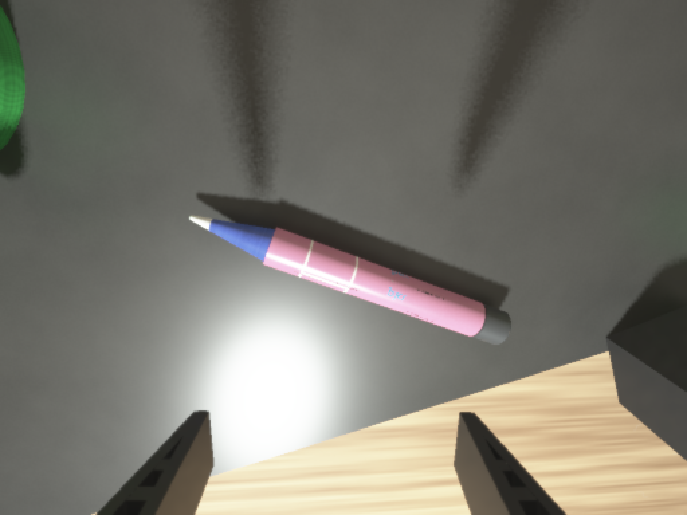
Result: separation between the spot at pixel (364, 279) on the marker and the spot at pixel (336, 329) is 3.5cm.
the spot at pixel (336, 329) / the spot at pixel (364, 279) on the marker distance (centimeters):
3.5
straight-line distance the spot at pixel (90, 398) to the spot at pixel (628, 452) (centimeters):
28.1
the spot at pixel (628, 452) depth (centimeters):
21.1
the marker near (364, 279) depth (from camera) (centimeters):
15
